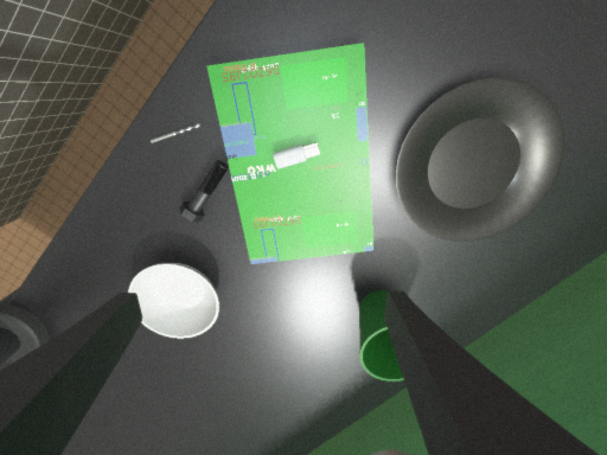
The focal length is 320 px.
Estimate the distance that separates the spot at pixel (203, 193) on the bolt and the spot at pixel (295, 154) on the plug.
About 11.5 cm
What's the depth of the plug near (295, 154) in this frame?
About 32.3 cm
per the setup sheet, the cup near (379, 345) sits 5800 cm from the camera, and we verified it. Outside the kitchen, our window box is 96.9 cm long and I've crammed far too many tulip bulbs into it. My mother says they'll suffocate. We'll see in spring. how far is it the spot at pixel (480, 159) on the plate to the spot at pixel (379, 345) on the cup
About 26 cm
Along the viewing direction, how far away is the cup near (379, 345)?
I think there's been a mix-up: it looks like 42.2 cm, not 5800 cm.
